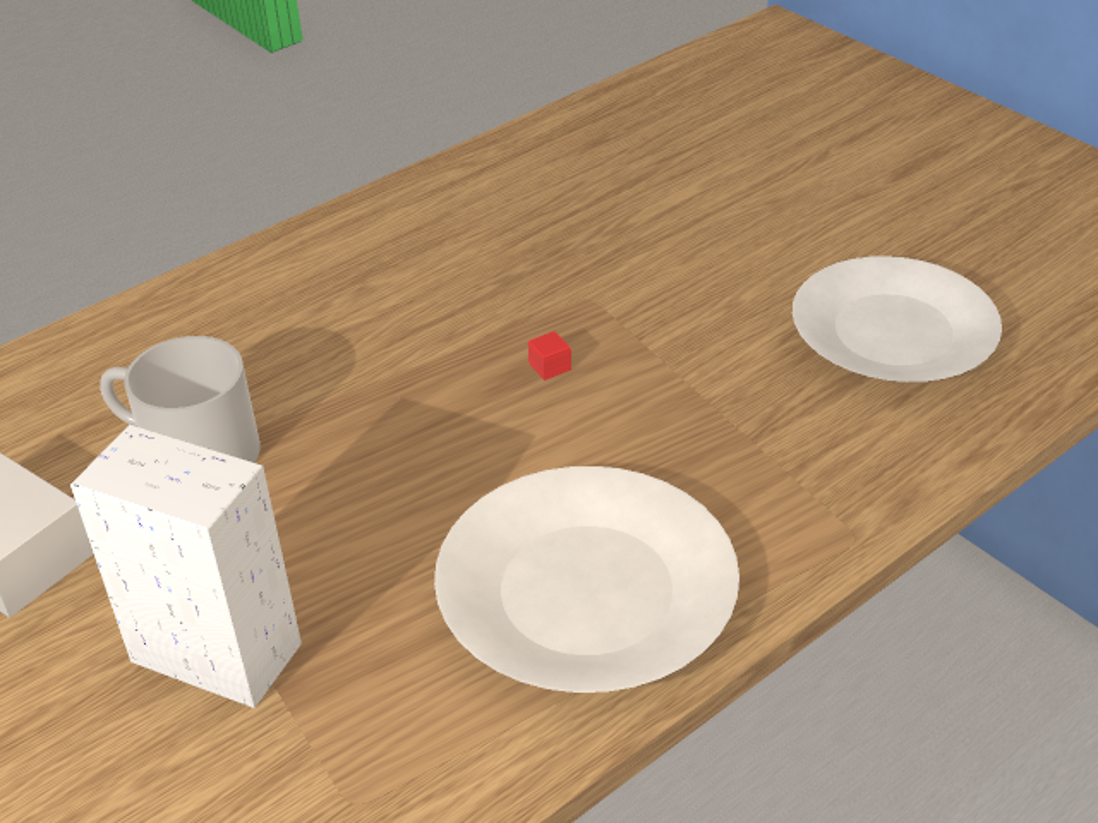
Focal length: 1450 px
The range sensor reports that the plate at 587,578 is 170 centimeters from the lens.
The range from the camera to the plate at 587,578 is 170 centimeters.
